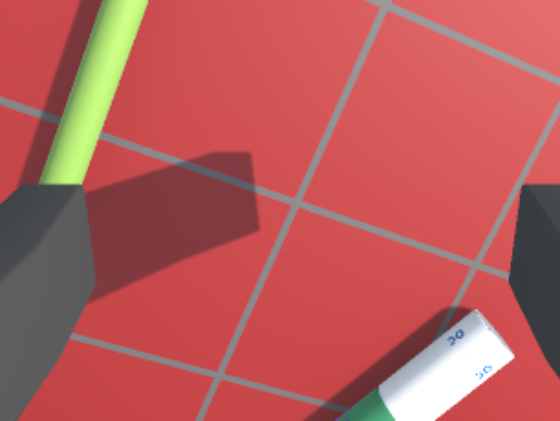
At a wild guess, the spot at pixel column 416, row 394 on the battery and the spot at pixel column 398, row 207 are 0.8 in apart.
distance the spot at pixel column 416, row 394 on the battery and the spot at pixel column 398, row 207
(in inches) 1.8 in
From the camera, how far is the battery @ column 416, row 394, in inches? 6.7 in
